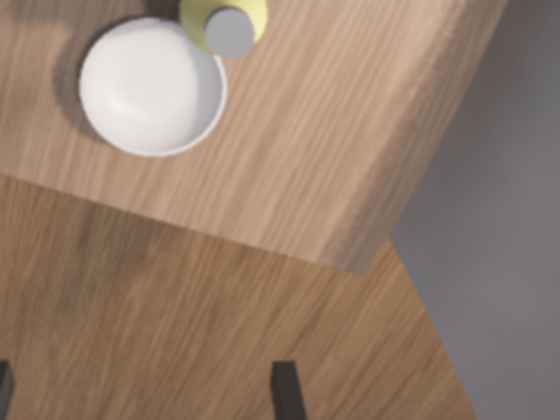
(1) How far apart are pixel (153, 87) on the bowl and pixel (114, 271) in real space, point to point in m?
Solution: Around 0.958 meters.
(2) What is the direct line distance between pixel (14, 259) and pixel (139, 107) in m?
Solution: Around 0.985 meters.
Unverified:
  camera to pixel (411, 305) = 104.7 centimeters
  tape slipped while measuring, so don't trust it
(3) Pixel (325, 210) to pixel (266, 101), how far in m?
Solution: Around 0.139 meters.
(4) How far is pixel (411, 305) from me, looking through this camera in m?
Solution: Around 1.596 meters.
